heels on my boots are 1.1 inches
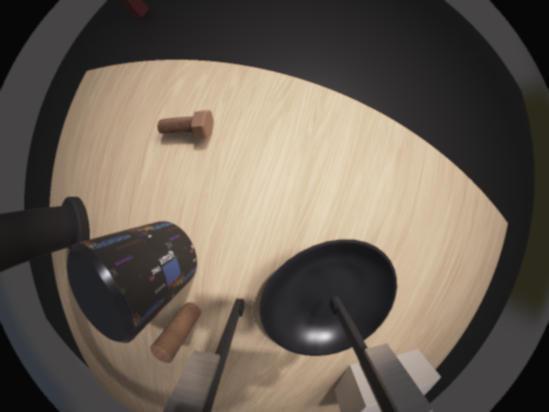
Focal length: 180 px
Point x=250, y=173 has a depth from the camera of 6.6 inches.
